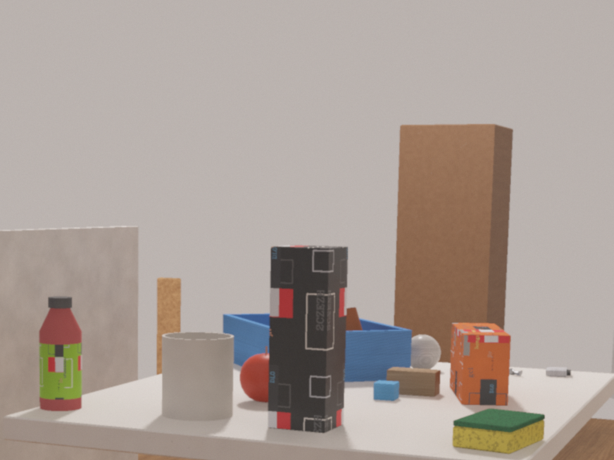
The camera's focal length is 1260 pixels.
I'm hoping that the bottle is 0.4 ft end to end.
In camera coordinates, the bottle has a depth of 5.2 ft.
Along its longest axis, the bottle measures 0.5 ft.
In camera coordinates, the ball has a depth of 6.5 ft.
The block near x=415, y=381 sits 5.7 ft from the camera.
